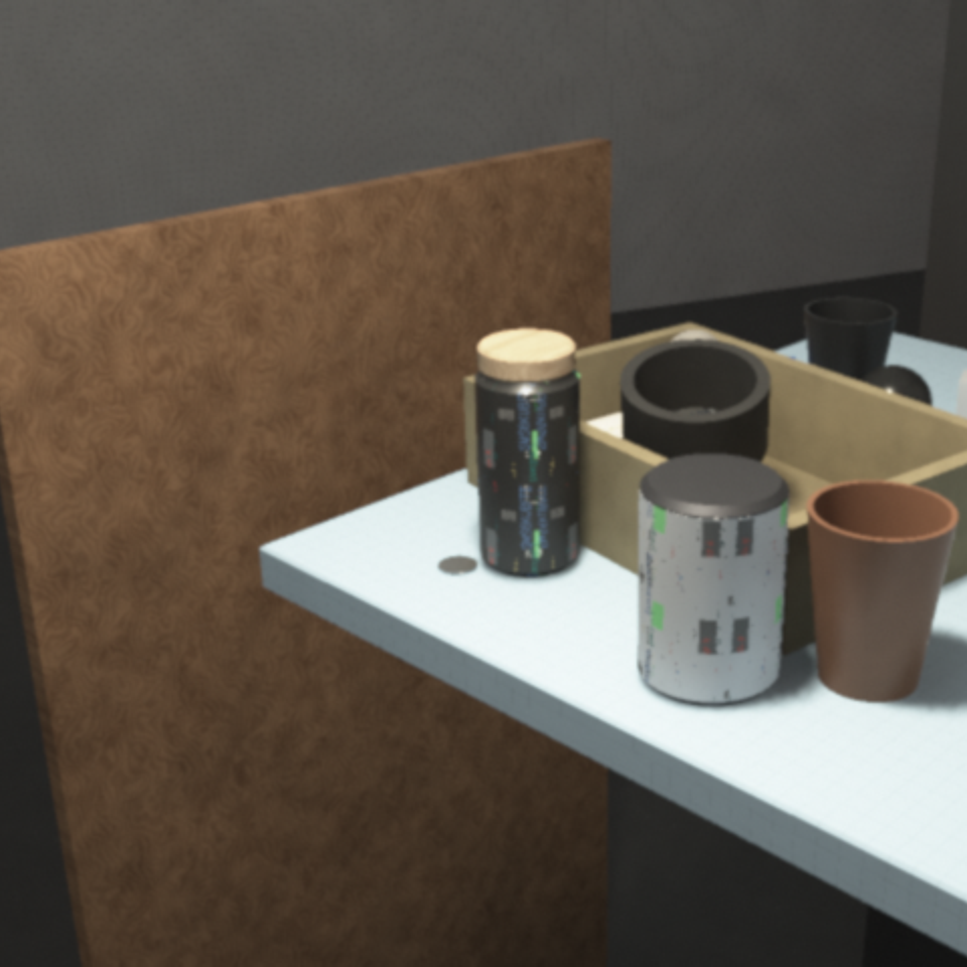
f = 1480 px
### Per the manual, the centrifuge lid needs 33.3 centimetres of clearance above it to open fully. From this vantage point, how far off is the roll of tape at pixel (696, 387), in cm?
95.8 centimetres

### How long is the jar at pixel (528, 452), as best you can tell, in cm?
14.3 centimetres

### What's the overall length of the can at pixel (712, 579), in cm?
12.6 centimetres

